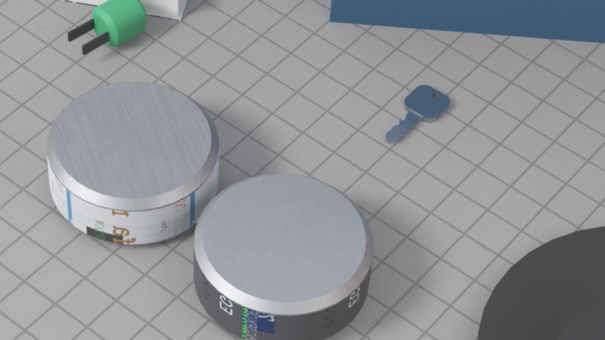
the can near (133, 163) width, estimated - 83mm
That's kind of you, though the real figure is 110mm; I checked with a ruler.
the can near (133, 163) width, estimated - 110mm
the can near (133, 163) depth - 1093mm
